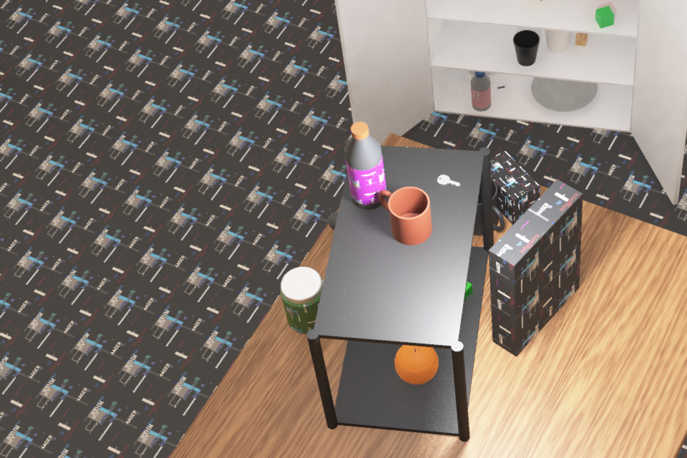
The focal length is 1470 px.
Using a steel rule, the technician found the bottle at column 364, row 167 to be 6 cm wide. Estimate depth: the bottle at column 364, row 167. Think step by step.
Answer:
Physical size = 6.0 cm (from the question)
Edge pixels: (347, 168), (382, 163)
Size in the image = sqrt((382 - 347)**2 + (168 - 163)**2) = 35 px
Distance = focal length * physical size / size in the image = 1470 * 6.0 / 35 = 252.0 cm
